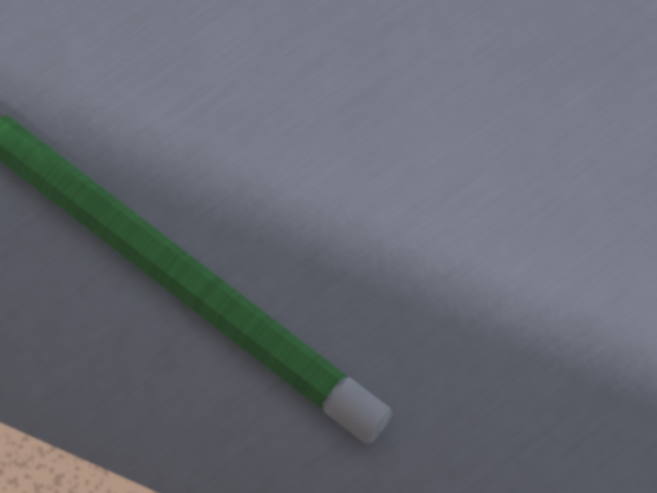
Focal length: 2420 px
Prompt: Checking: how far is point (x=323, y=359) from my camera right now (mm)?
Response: 560

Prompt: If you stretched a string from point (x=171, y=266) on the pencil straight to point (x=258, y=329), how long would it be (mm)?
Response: 25

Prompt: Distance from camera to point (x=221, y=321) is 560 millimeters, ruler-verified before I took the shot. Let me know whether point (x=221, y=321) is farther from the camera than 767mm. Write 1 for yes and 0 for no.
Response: 0

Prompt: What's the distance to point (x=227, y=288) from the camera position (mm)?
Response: 563

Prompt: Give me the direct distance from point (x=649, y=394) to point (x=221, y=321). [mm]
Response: 101

